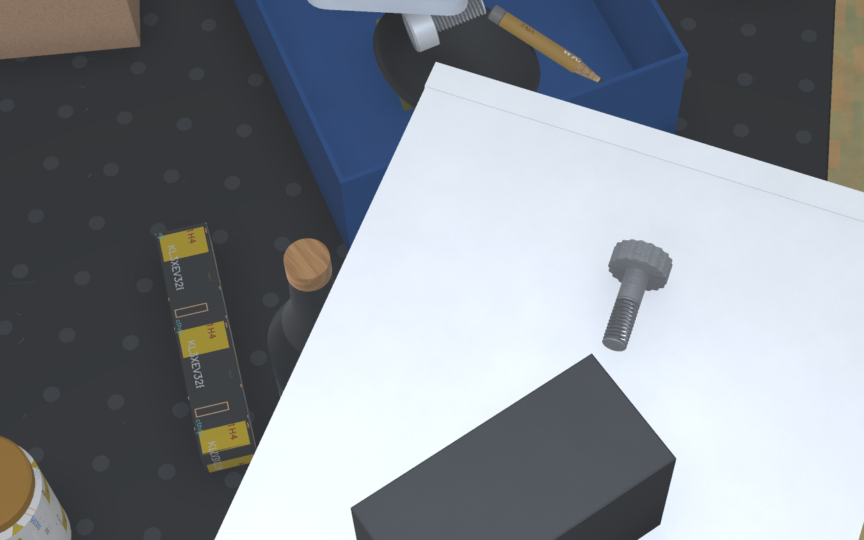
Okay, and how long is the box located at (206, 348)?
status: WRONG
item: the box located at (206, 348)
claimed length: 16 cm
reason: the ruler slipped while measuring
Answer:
20.7 cm.
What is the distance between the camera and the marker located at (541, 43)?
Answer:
151 cm.
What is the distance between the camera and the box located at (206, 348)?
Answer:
141 cm.
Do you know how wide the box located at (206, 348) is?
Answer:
4.3 cm.
